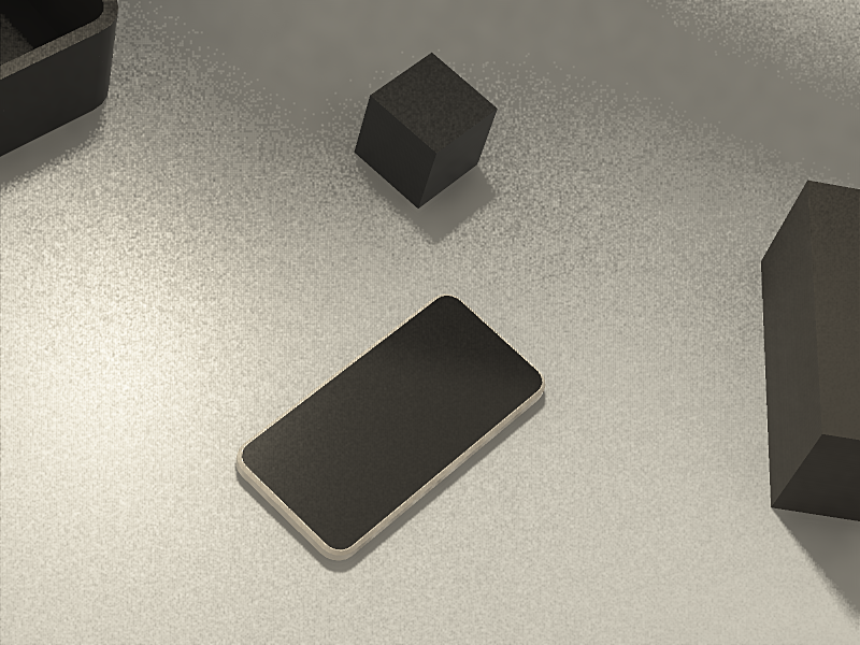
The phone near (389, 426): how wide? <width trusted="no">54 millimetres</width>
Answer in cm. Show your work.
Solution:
Depth ≈ 96.8 cm
Endpoints: (343, 366), (439, 482)
Size in the image = √((439 - 343)² + (482 - 366)²) = 151 px
Focal length ≈ 2100 px
True size = depth · size in the image / focal length = 96.8 · 151 / 2100 = 7.0 cm
